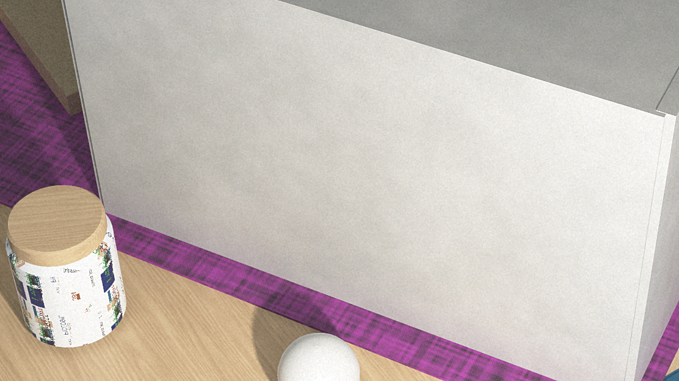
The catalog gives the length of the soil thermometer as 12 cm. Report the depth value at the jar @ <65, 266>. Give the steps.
Actual size ≈ 11.7 cm
Endpoints: (46, 187), (85, 343)
Size in the image = √((85 - 46)² + (343 - 187)²) = 161 px
Focal length ≈ 1530 px
Distance from the camera = focal length · actual size / size in the image = 1530 · 11.7 / 161 = 111.2 cm
